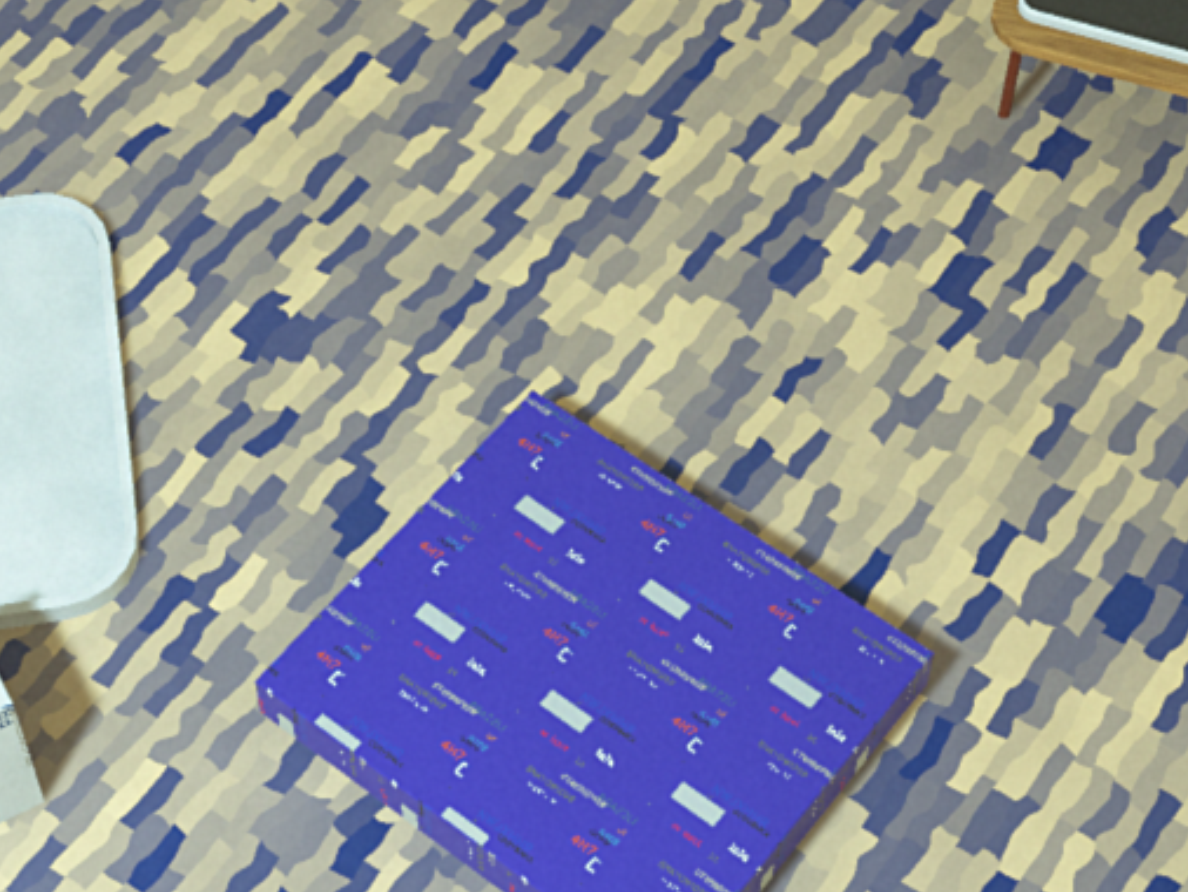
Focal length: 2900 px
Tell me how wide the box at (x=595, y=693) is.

Around 0.24 m, I'd say.

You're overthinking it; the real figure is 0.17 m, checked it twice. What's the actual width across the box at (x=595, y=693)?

0.17 m wide.

